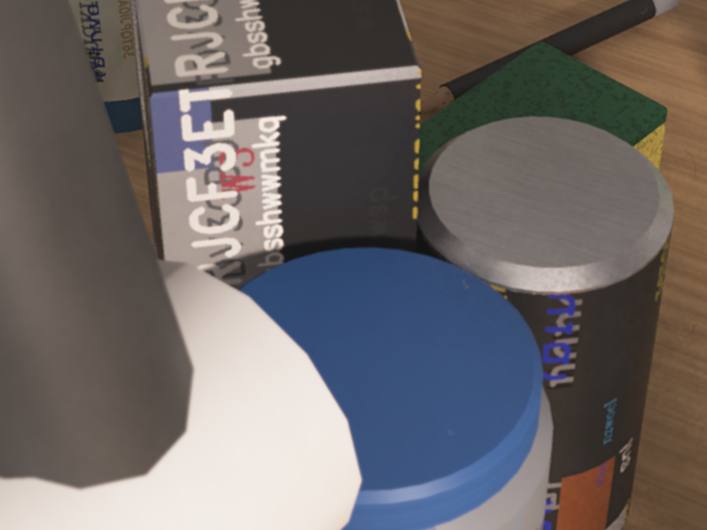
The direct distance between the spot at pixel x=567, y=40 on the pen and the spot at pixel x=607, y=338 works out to 0.258 m.
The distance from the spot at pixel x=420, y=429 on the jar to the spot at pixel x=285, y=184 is 0.073 m.
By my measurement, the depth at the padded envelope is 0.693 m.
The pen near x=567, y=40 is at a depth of 0.721 m.
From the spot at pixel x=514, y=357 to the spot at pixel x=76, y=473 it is 0.144 m.
